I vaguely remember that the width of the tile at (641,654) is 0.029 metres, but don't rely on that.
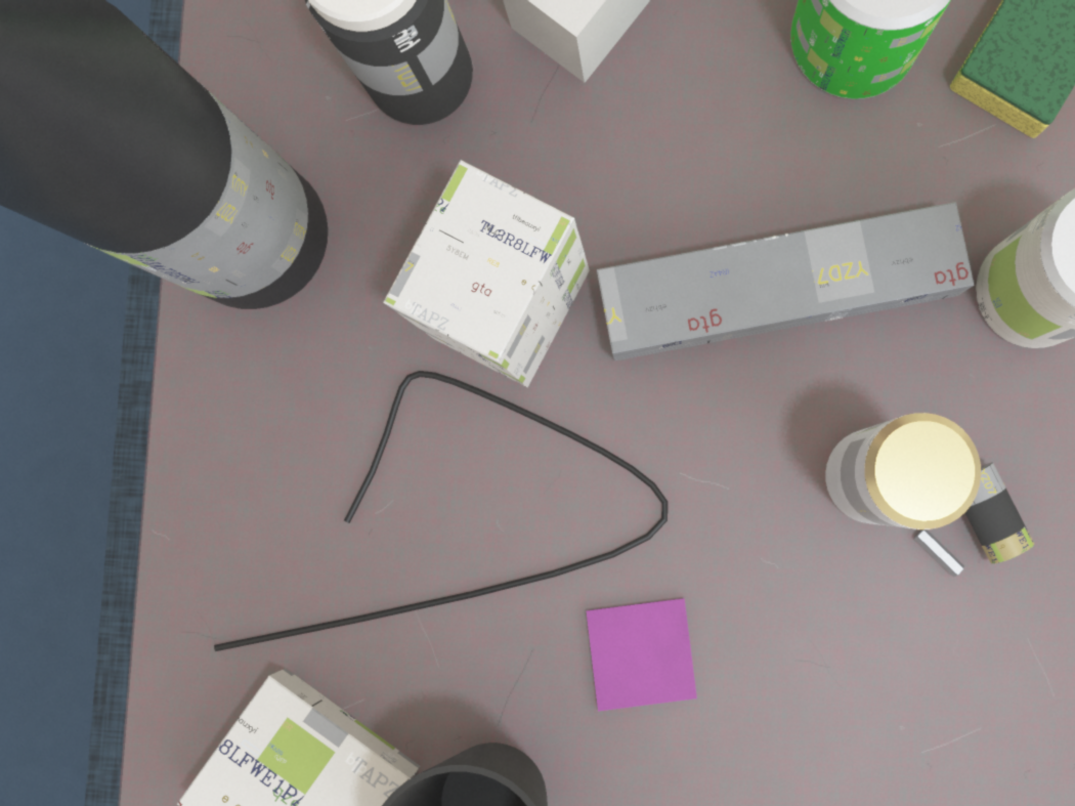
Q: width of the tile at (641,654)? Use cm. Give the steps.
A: Depth ~ 65.7 cm
Edge pixels: (591, 660), (690, 648)
Apparent size = sqrt((690 - 591)**2 + (660 - 648)**2) = 100 px
Focal length ~ 1190 px
True size = depth * apparent size / focal length = 65.7 * 100 / 1190 = 5.5 cm
